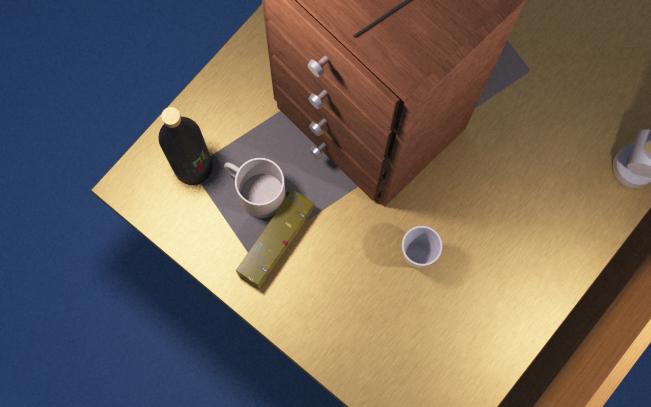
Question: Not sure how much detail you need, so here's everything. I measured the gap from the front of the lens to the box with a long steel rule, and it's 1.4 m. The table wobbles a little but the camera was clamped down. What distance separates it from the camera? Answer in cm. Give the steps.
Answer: Depth = 140.0 cm (from the question)
Answer: 140.0 cm
